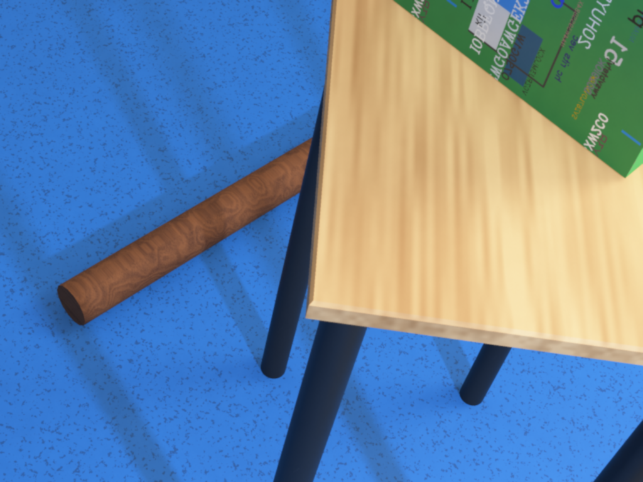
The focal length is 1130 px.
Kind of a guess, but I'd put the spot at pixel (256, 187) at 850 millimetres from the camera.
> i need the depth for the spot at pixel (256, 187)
654 millimetres
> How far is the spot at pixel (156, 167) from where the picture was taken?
684 millimetres
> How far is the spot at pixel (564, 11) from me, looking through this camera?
317 millimetres
